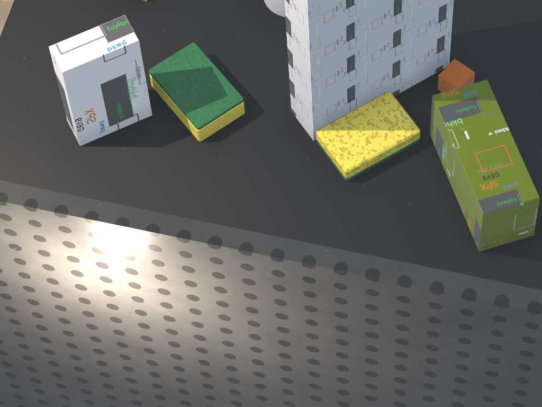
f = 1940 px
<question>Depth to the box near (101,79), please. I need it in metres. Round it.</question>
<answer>2.3 metres</answer>
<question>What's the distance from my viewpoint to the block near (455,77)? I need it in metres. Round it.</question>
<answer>2.4 metres</answer>
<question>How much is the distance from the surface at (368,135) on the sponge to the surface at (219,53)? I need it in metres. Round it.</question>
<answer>0.2 metres</answer>
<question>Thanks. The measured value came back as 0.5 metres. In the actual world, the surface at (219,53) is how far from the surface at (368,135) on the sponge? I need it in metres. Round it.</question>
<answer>0.5 metres</answer>
